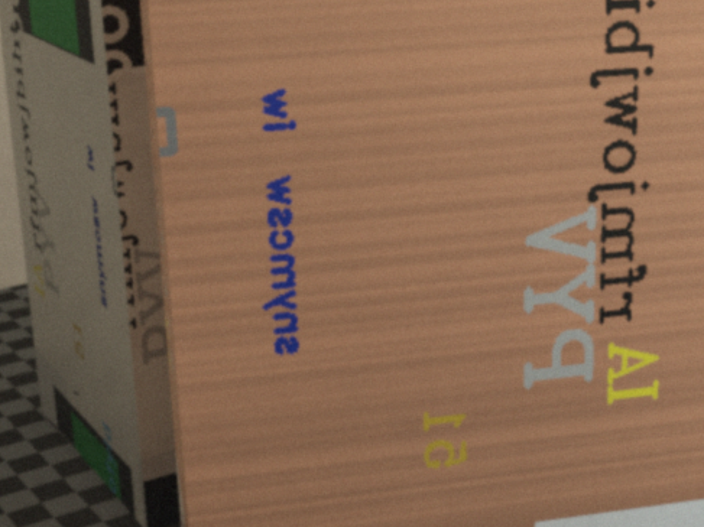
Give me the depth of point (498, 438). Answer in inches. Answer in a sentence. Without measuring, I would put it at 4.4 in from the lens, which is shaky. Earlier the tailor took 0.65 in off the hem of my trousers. The distance between the lens and point (498, 438) is 11.9 in.
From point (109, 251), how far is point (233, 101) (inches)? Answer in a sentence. As the crow flies, point (109, 251) to point (233, 101) is 4.3 in.
